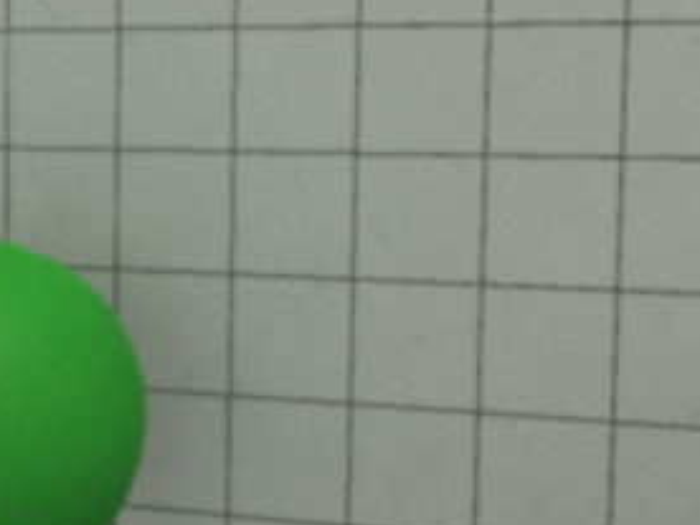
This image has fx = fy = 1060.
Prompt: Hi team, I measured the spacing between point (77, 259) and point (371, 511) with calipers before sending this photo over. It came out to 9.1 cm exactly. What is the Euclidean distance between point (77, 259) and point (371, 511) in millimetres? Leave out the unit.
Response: 91

